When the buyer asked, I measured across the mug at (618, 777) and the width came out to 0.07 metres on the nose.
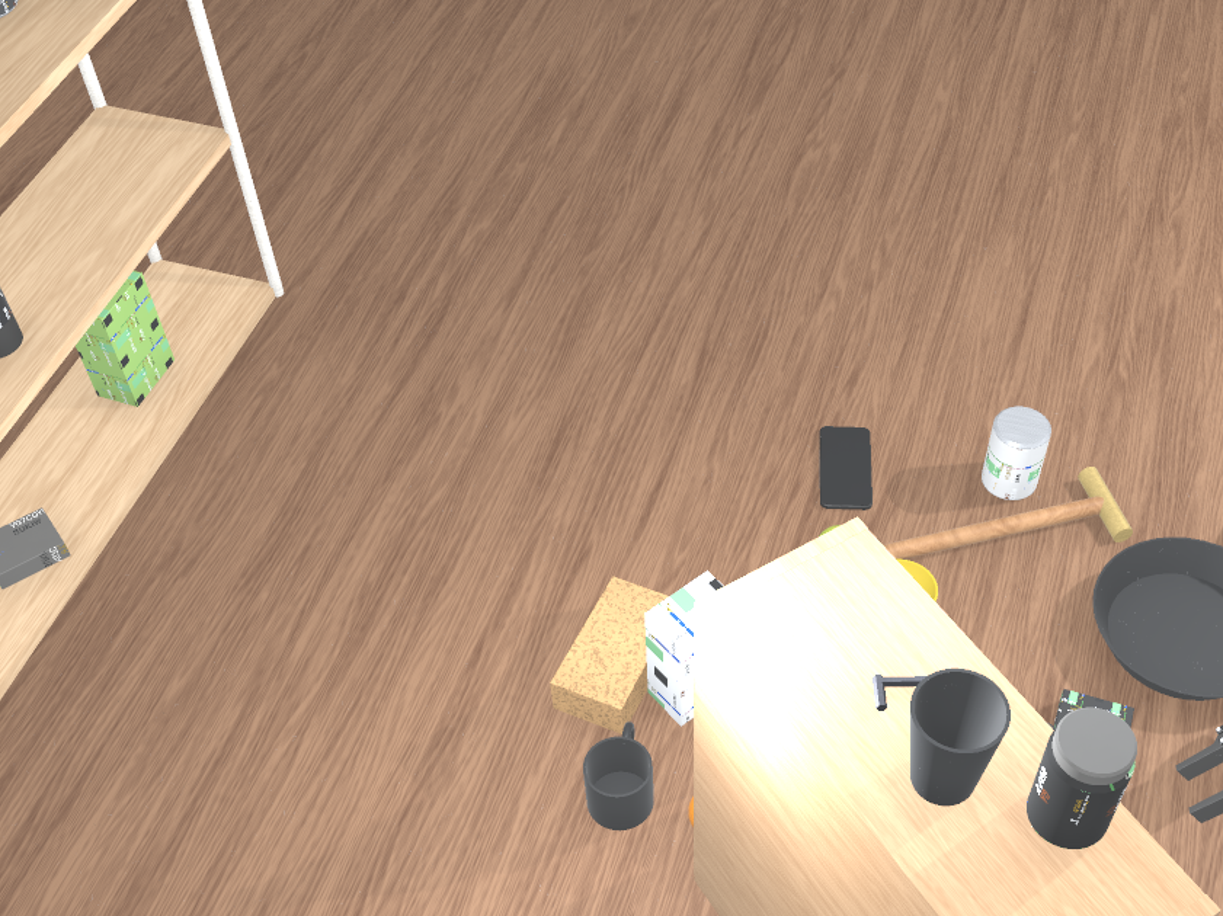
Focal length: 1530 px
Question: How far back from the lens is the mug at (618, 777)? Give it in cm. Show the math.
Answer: True size = 7.0 cm, as given
Edge pixels: (583, 777), (652, 774)
Size in pixels = √((652 − 583)² + (777 − 774)²) = 69 px
Depth = focal length × true size / size in pixels = 1530 × 7.0 / 69 = 155.2 cm
